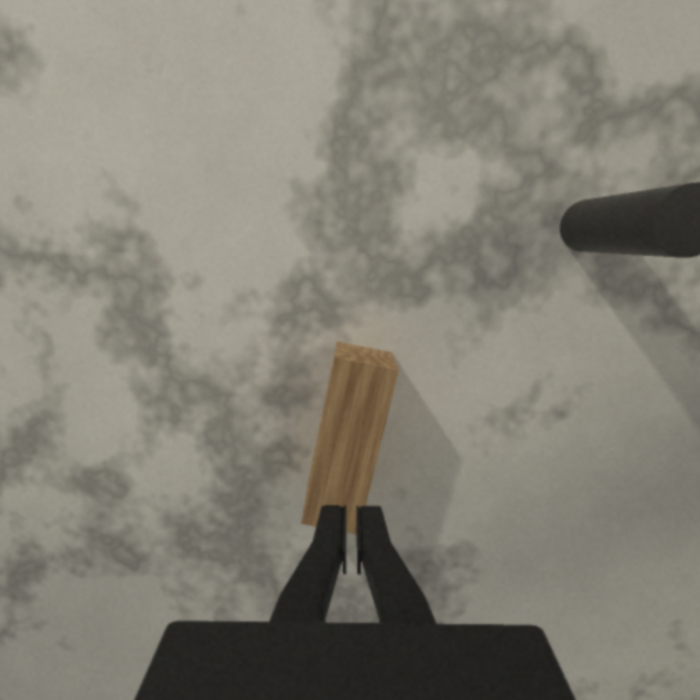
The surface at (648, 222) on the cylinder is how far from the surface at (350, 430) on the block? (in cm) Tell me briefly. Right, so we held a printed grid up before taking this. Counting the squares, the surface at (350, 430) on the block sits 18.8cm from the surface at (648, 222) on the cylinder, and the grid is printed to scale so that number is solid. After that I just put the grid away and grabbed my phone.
Straight line: 18.8cm.
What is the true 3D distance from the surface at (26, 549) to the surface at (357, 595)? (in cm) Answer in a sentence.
I get 26.9cm.
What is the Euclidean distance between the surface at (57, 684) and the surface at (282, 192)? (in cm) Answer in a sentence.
It comes to 45.9cm.
